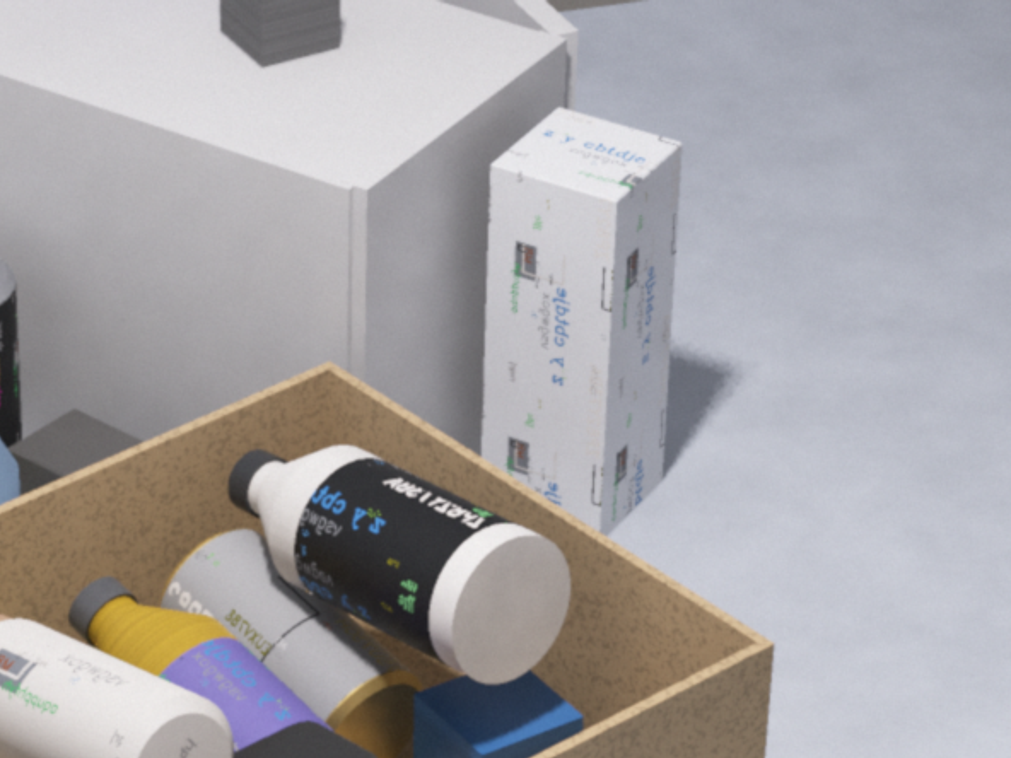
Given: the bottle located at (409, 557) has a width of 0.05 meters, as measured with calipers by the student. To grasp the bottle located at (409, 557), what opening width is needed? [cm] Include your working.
Real size = 5.0 cm (your figure)
So the width is 5.0 cm.
